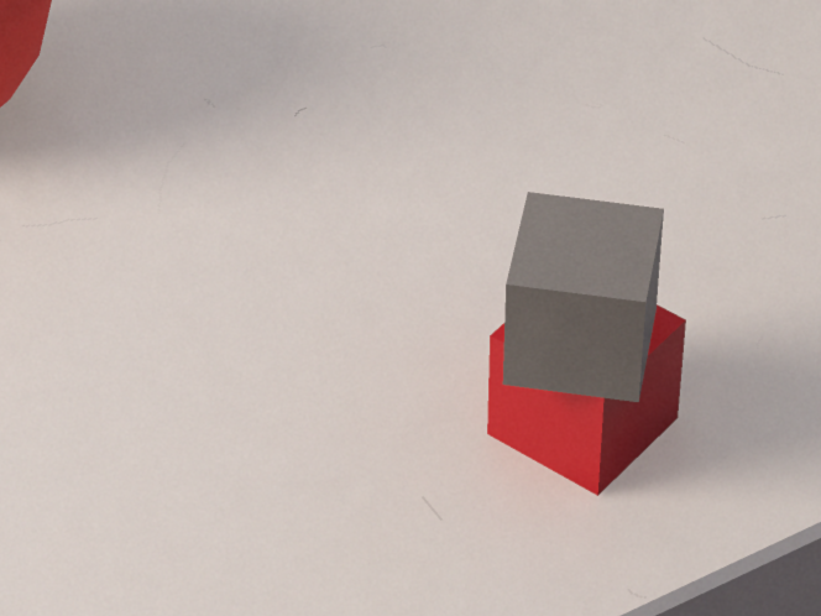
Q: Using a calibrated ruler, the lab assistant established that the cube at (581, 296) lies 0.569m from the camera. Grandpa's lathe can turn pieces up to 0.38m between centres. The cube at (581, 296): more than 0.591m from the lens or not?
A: No
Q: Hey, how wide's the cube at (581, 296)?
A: 0.025m
